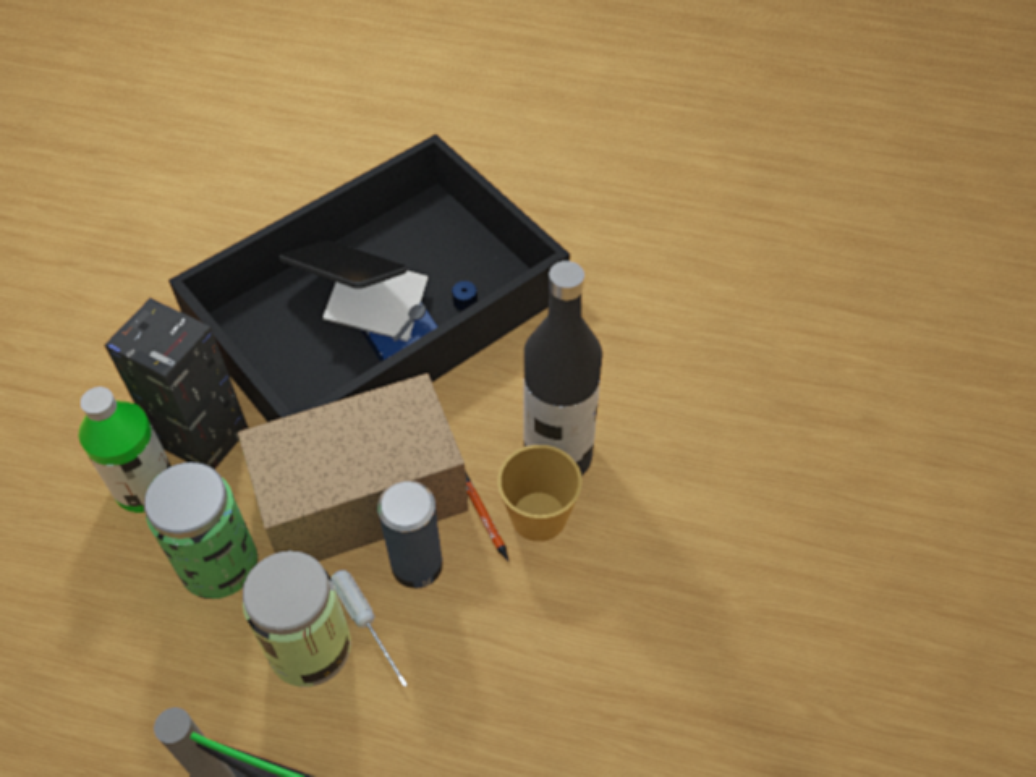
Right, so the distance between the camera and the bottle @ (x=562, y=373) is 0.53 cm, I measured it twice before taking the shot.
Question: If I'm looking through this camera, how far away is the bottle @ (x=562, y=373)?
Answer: It looks closer to 102.8 cm, so I'd double-check that 0.53 cm.

